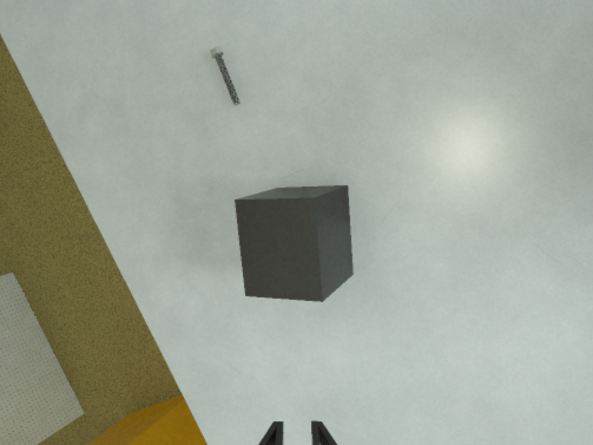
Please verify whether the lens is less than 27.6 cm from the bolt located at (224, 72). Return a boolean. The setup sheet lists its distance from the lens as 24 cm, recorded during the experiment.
true
